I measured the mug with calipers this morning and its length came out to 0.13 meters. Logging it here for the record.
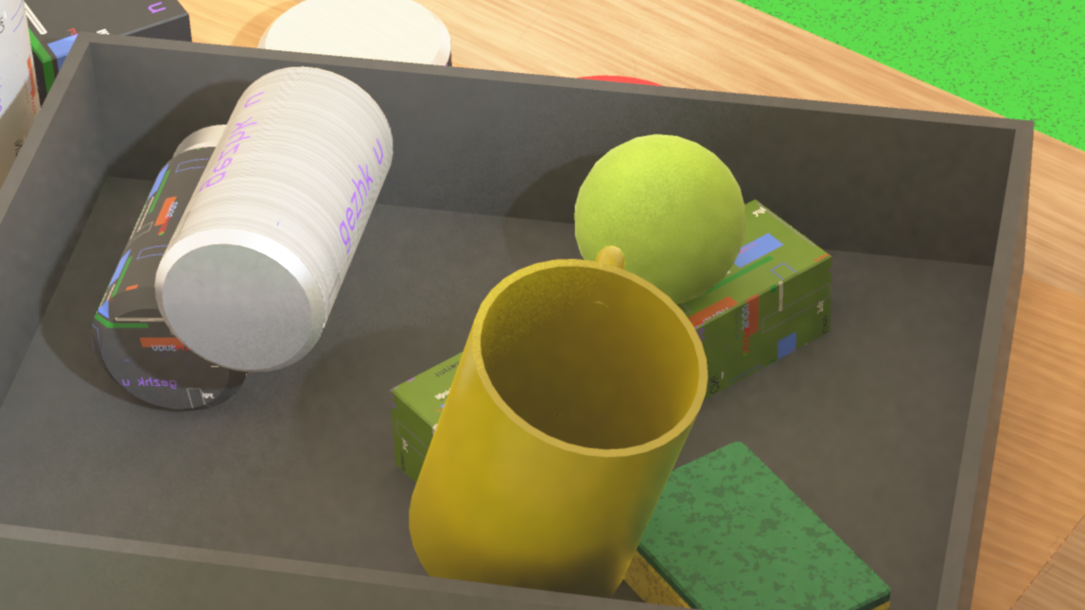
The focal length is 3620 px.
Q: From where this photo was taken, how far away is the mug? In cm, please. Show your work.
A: True size ≈ 13.0 cm (given)
Opposite edges: (508, 586), (624, 260)
Apparent size = √((624 − 508)² + (586 − 260)²) = 346 px
Distance = focal length × true size ÷ apparent size = 3620 × 13.0 ÷ 346 = 136.0 cm
